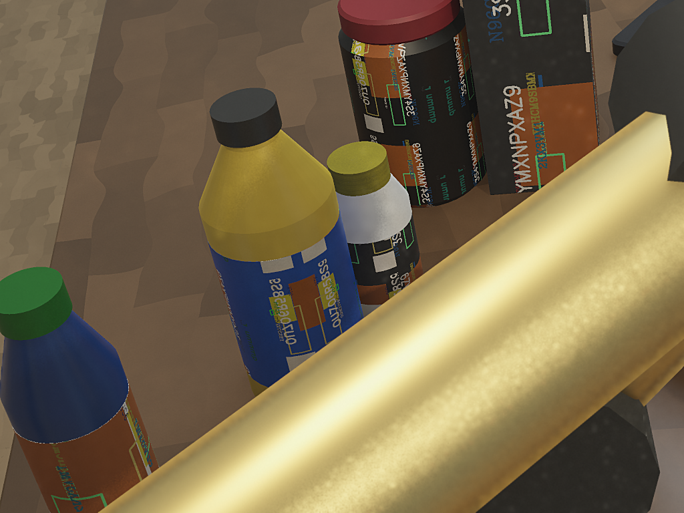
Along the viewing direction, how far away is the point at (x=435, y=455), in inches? Somewhere near 11 in.
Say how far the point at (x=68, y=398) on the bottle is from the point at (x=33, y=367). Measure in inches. It's about 0.7 in.
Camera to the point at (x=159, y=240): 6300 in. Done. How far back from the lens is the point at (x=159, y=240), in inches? About 31.7 in, going by the photo. Is 6300 in a typo?
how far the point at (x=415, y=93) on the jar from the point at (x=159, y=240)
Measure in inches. approx 7.3 in
